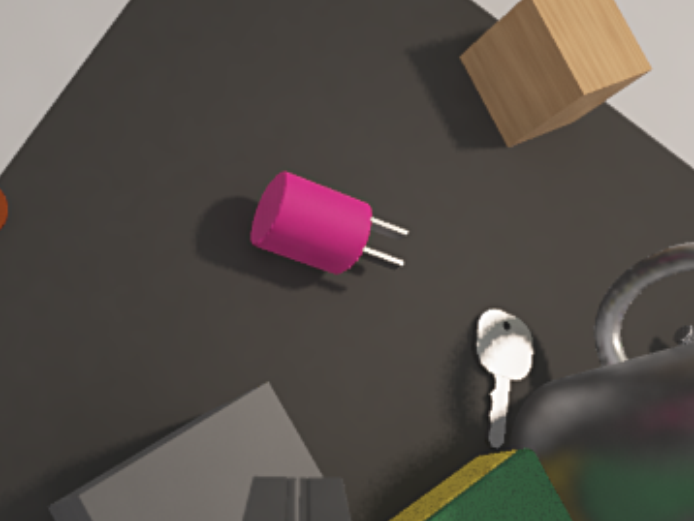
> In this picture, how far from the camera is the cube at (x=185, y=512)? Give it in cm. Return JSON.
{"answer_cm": 19}
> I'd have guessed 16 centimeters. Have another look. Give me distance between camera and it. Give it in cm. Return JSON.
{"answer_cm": 19}
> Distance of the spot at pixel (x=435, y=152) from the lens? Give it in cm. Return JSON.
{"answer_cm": 35}
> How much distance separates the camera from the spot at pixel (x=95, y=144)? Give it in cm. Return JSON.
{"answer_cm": 27}
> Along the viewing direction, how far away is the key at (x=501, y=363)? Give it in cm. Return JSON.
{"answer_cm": 32}
